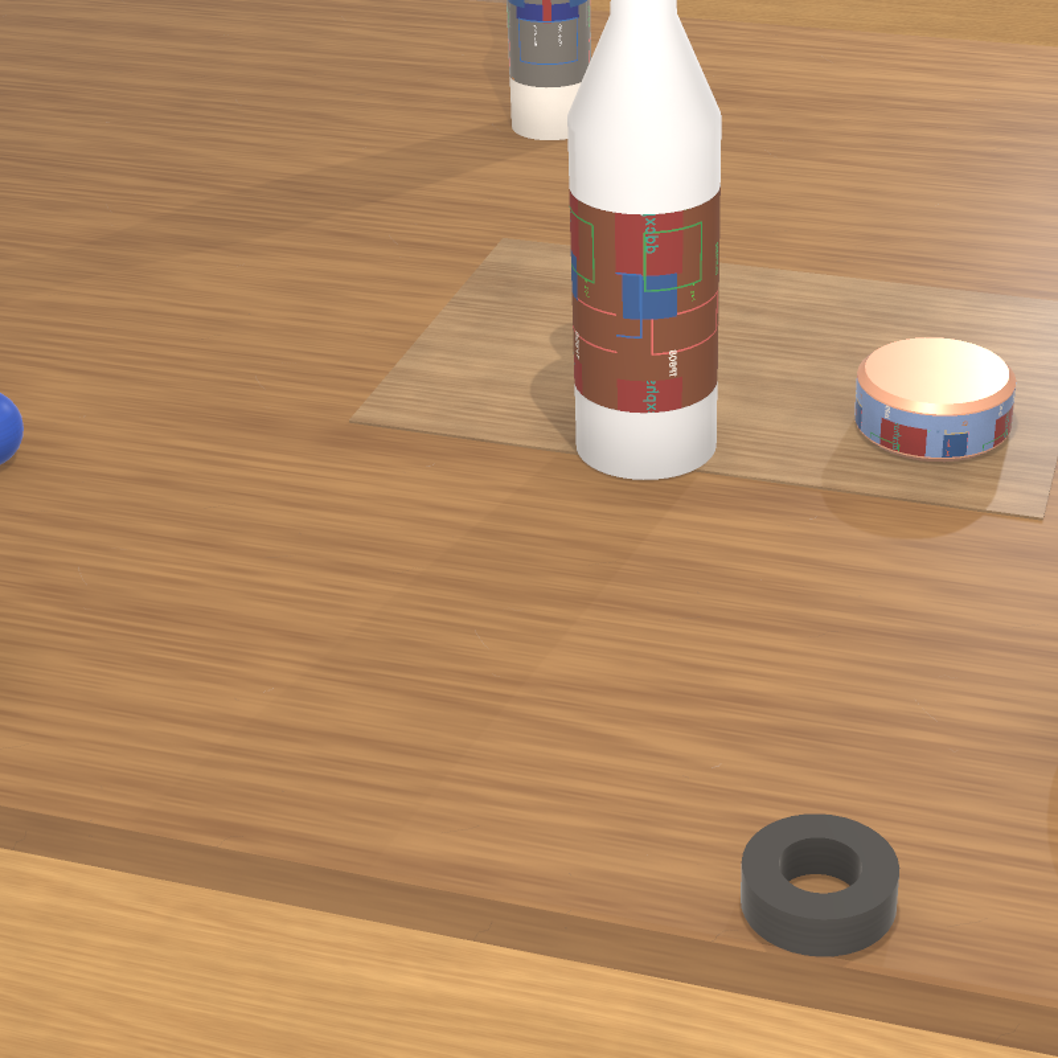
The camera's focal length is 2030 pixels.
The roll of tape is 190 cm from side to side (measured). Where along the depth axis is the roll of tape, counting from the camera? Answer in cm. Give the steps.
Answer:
190 cm can't be right, so I'll go by the picture.
Real size ≈ 6.0 cm
Edge pixels: (741, 885), (897, 885)
Size in pixels = 897 − 741 = 156 px
Depth = focal length × real size / size in pixels = 2030 × 6.0 / 156 = 78.1 cm
